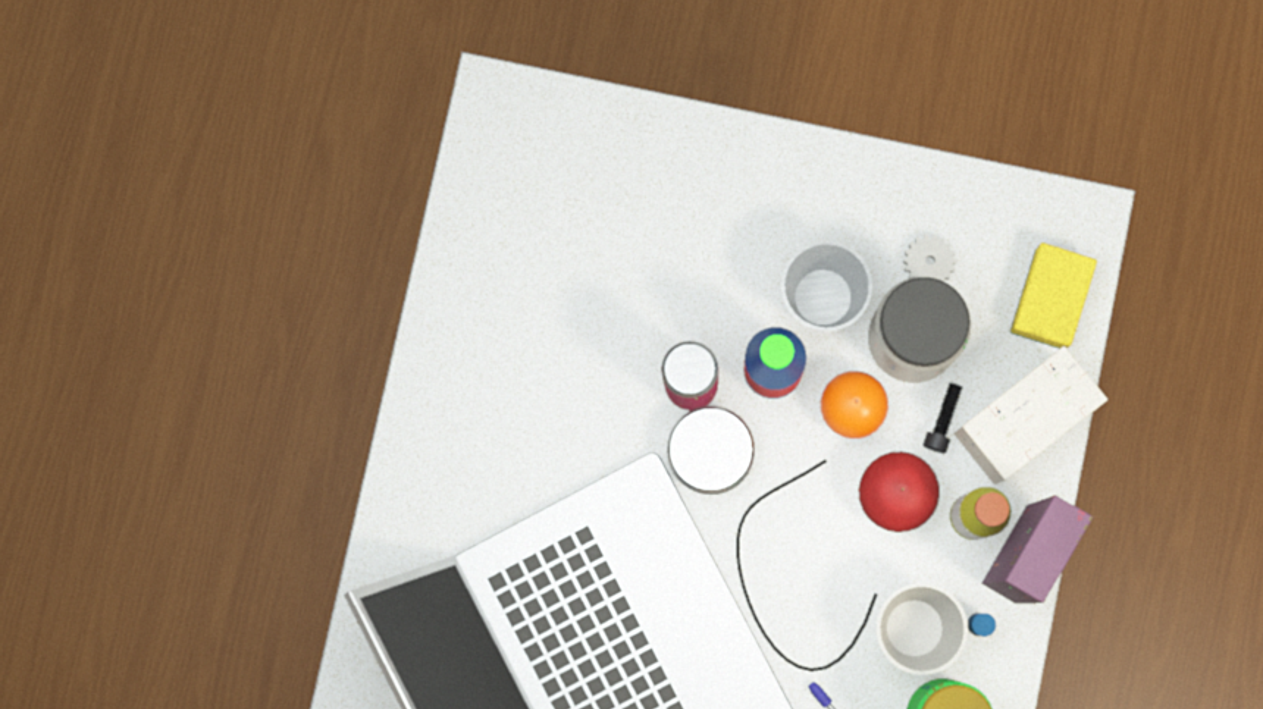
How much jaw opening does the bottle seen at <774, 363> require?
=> Around 0.06 m
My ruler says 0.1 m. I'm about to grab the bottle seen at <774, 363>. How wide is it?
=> 0.1 m
